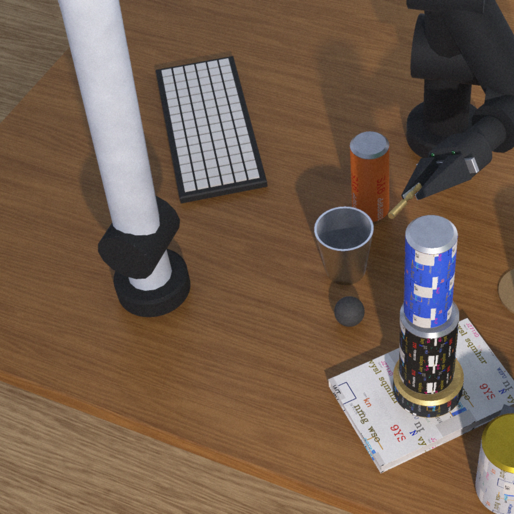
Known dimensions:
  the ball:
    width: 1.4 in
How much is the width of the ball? 1.4 in.
